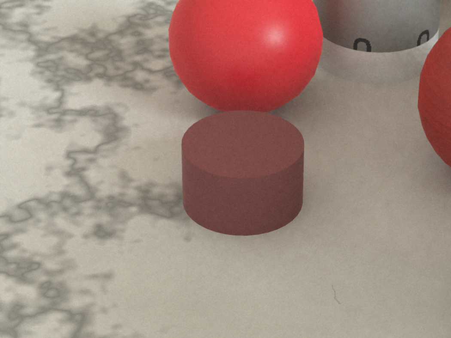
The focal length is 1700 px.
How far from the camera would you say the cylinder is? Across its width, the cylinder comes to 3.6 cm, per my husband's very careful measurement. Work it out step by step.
Physical size ≈ 3.6 cm, as given
Edges: (182, 173), (303, 173)
Apparent size = 303 - 182 = 121 px
Distance = focal length · physical size / apparent size = 1700 · 3.6 / 121 = 50.6 cm
